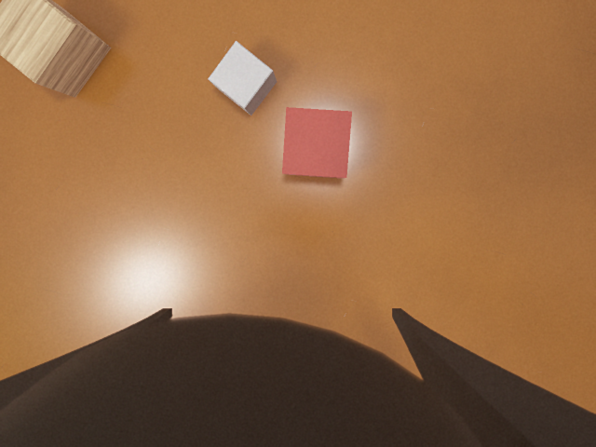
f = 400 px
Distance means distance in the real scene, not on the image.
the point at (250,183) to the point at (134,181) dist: 3.5 inches
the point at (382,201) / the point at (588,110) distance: 6.2 inches
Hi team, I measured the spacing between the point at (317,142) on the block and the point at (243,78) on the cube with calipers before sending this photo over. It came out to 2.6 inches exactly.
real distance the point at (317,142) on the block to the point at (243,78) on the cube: 2.6 inches
